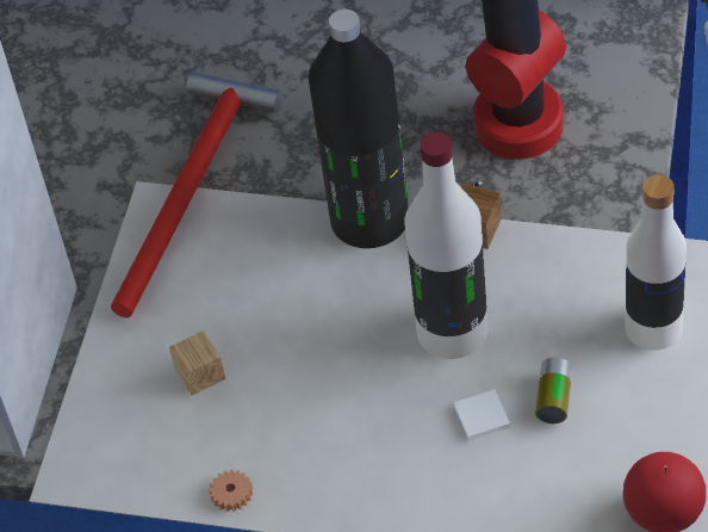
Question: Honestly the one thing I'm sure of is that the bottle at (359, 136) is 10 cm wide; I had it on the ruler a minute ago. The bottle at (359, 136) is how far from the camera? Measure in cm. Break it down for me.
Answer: Real size: about 10.0 cm, as given
Opposite edges: (318, 133), (398, 124)
Size in pixels = sqrt((398 - 318)^2 + (133 - 124)^2) = 81 px
Focal length: about 2230 px
Distance = focal length * real size / size in pixels = 2230 * 10.0 / 81 = 275.3 cm
